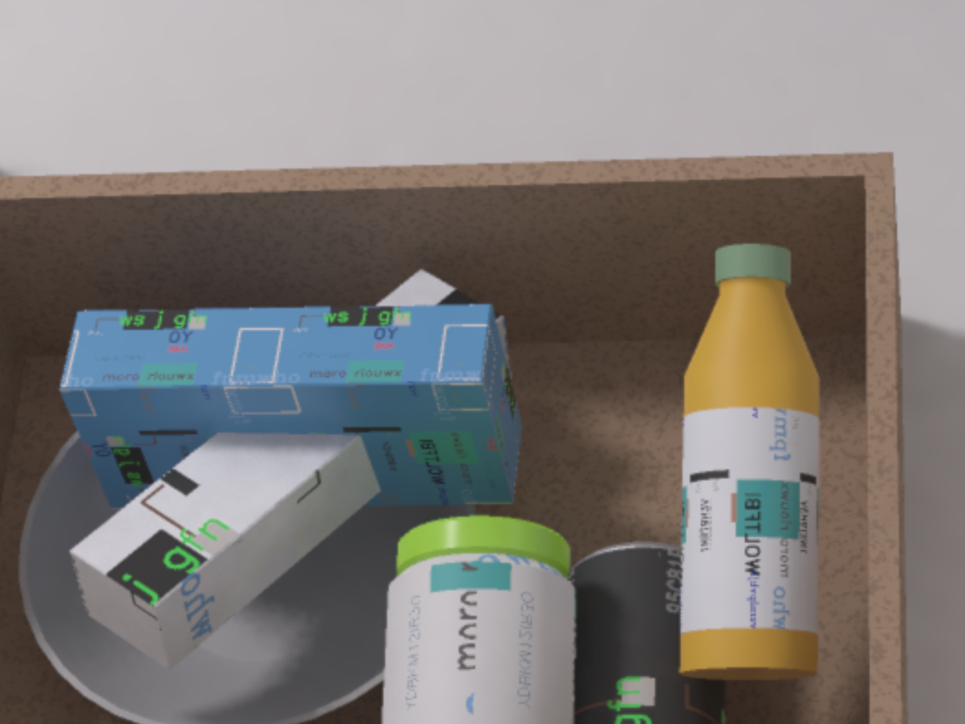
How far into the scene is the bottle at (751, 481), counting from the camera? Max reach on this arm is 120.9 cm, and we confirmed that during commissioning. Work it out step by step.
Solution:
Real size ≈ 17.2 cm
Edge pixels: (748, 679), (752, 244)
Apparent size = √((752 - 748)² + (679 - 244)²) = 435 px
Focal length ≈ 3170 px
Depth = focal length × real size / apparent size = 3170 × 17.2 / 435 = 125.3 cm
